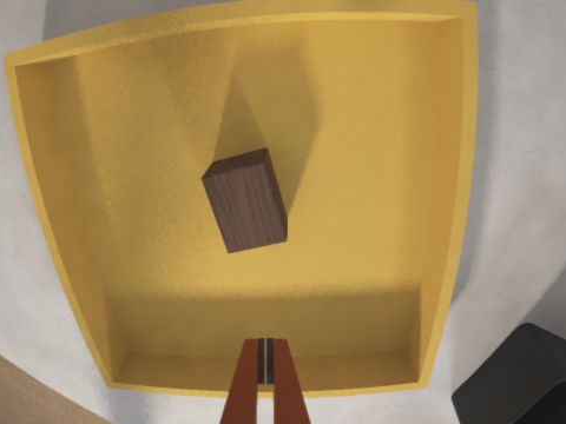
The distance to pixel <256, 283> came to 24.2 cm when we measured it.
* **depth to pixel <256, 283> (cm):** 24.2
